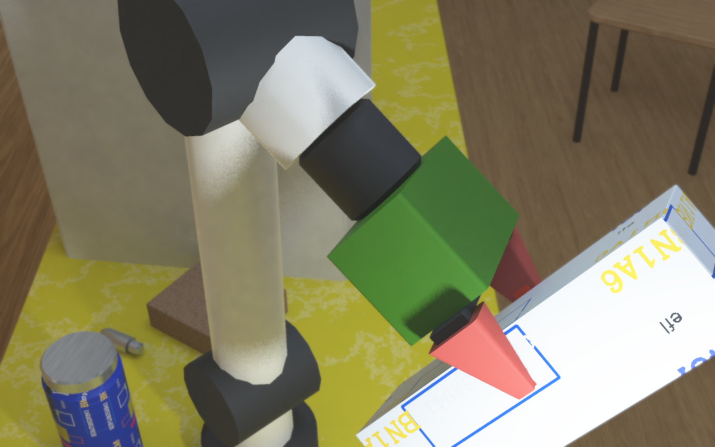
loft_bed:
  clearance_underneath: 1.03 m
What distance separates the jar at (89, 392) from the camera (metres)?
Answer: About 0.792 m.
